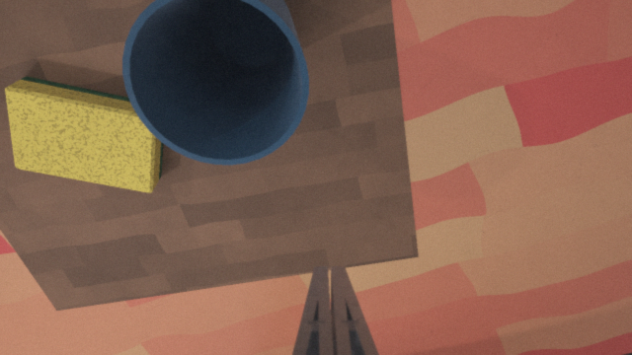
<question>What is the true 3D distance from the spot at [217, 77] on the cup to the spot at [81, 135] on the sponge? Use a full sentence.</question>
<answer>Measured point to point, the spot at [217, 77] on the cup and the spot at [81, 135] on the sponge are 10.8 cm apart.</answer>
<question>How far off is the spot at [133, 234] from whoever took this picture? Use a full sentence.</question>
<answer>The range from the camera to the spot at [133, 234] is 37.6 cm.</answer>
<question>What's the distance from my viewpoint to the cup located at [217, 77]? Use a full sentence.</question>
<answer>Measured from the camera, the cup located at [217, 77] is 27.3 cm away.</answer>
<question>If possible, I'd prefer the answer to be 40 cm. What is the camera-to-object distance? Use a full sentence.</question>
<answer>The camera is separated from the cup located at [217, 77] by 27.3 cm.</answer>
